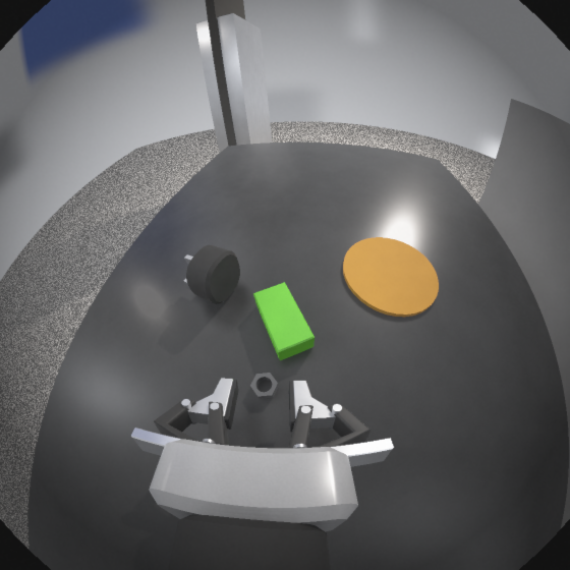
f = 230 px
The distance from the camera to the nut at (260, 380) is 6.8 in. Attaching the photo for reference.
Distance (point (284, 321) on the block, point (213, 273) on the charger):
2.9 in
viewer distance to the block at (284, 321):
7.4 in
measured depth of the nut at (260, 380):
6.8 in
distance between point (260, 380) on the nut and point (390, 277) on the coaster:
6.6 in
